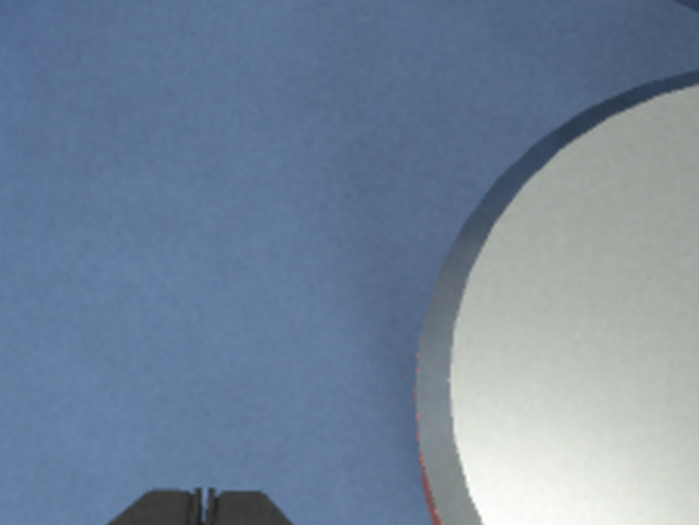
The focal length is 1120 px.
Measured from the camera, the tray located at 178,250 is 18cm away.
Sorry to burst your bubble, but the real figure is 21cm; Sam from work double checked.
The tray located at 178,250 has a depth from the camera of 21cm.
